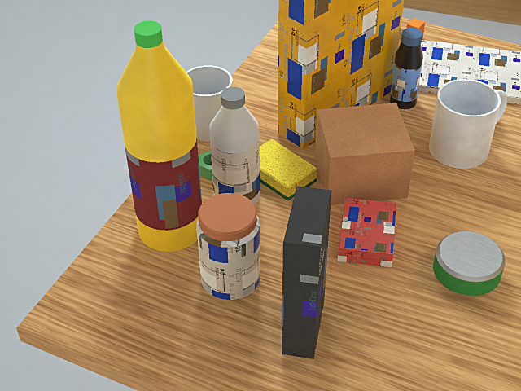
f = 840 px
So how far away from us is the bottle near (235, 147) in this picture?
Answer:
42.4 in
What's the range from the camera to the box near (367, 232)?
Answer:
42.8 in
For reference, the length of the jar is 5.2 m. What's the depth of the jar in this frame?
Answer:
38.1 in
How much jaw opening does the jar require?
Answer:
2.8 in
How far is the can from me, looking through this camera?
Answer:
40.7 in
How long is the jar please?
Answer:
It looks closer to 5.2 in, so I'd double-check that 5.2 m.
